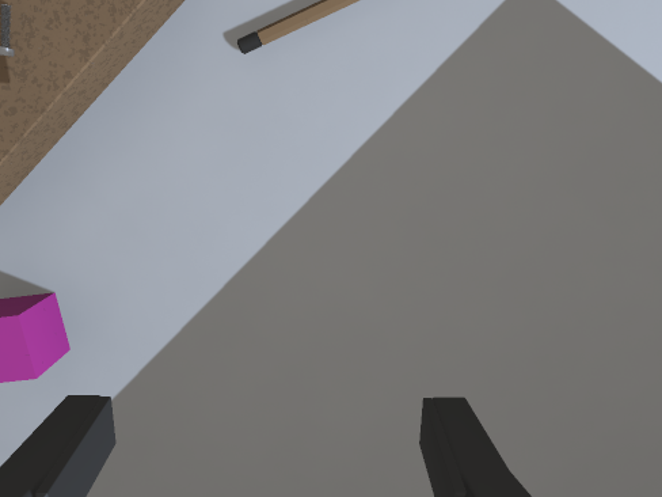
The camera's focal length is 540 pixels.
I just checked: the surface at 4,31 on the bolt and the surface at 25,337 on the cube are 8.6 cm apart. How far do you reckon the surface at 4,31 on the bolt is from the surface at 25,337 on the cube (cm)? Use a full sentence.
The direct distance between the surface at 4,31 on the bolt and the surface at 25,337 on the cube works out to 8.6 cm.
